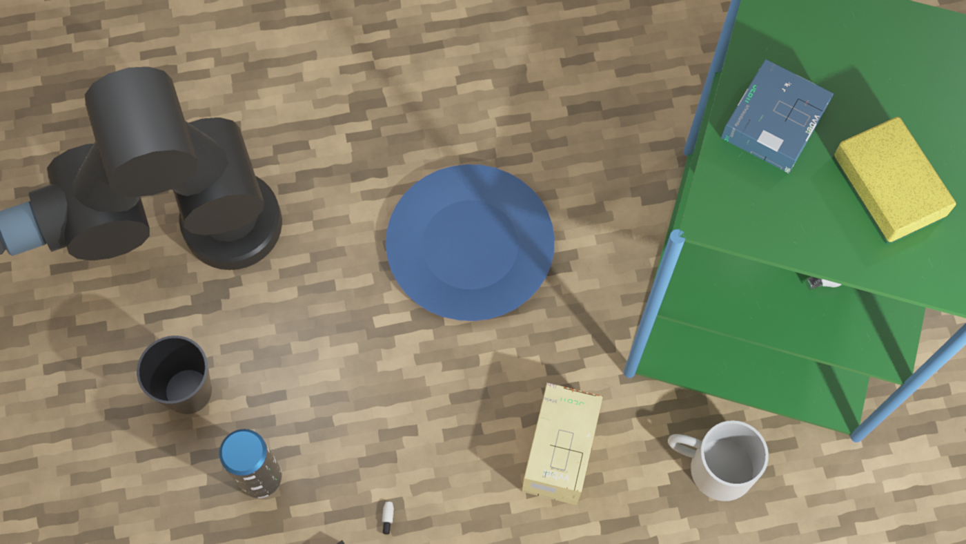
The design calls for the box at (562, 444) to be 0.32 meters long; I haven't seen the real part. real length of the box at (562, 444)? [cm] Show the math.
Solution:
Depth: about 160.7 cm
Opposite edges: (549, 497), (575, 389)
Apparent size = sqrt((575 - 549)^2 + (497 - 389)^2) = 111 px
Focal length: about 1370 px
True size = depth * apparent size / focal length = 160.7 * 111 / 1370 = 13.0 cm
